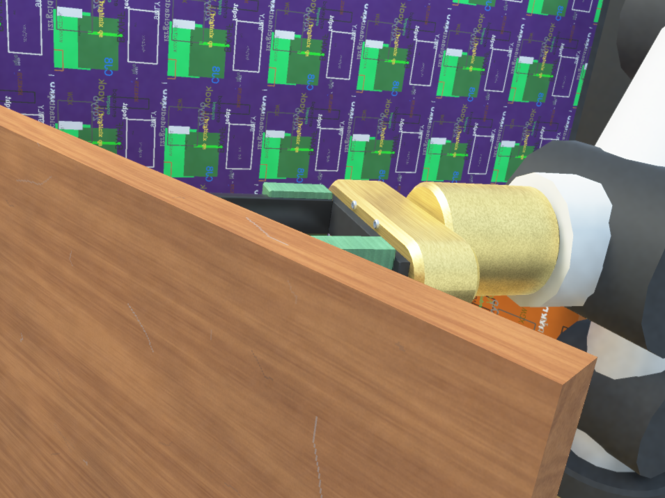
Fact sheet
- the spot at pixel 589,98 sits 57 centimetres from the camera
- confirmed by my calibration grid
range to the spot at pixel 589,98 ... 57 centimetres
